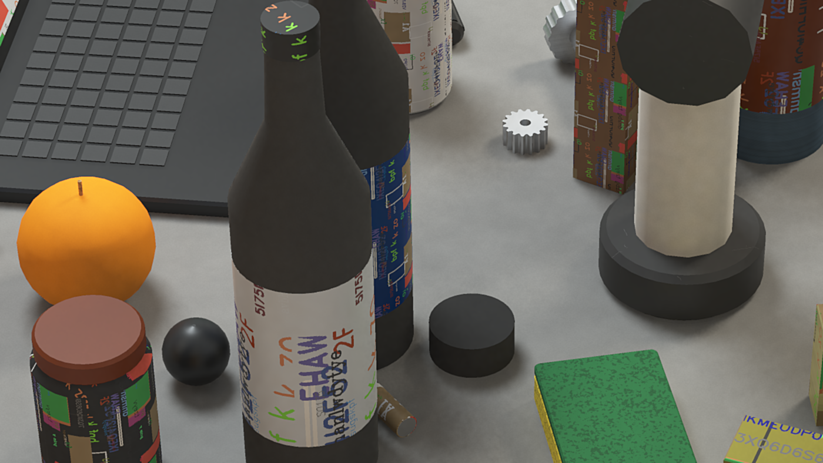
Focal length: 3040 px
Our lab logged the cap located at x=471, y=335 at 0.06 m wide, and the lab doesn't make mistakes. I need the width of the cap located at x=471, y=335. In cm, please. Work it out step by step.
Physical span = 6.0 cm, as given
There's nothing to calculate: the width is 6.0 cm.
